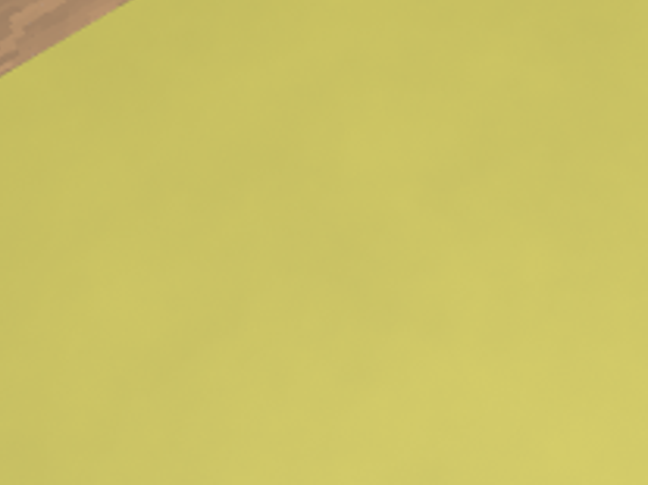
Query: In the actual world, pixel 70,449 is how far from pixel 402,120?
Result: 17 cm.
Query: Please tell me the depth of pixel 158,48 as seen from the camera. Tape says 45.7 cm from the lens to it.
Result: 45.7 cm.
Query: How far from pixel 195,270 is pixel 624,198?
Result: 16 cm.
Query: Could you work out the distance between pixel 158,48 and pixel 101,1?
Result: 124 cm.
